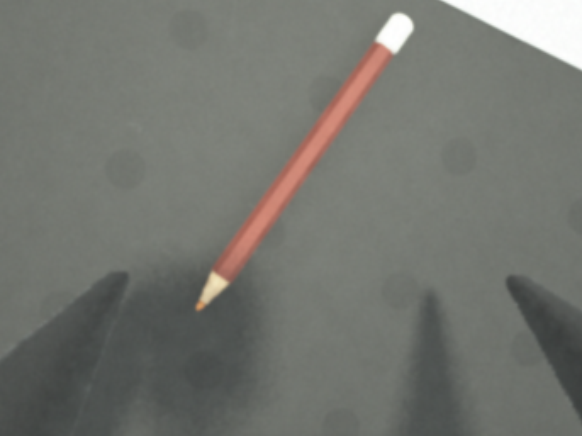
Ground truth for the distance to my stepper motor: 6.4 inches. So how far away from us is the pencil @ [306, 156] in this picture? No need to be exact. Approx. 7 inches.
